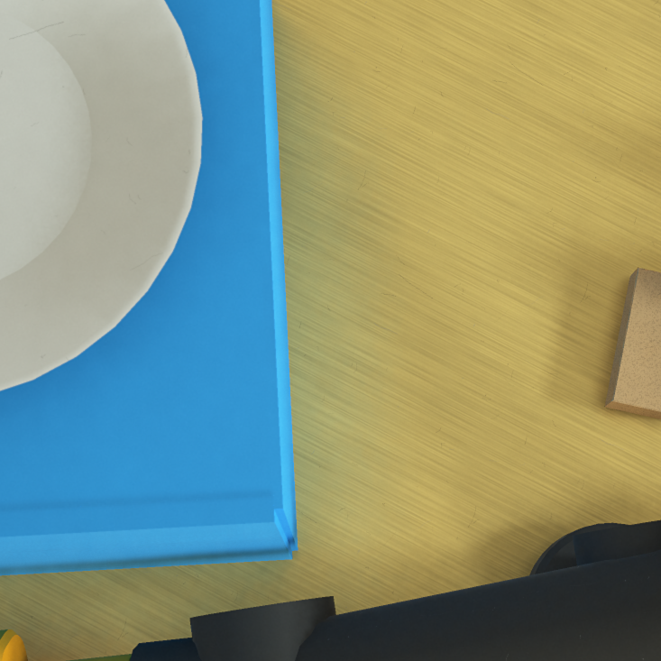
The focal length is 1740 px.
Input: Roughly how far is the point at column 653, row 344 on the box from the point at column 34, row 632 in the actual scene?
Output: 412 mm
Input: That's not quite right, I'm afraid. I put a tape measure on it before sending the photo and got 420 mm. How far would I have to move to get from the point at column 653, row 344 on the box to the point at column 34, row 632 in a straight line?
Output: 420 mm
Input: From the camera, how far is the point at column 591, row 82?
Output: 1133 mm
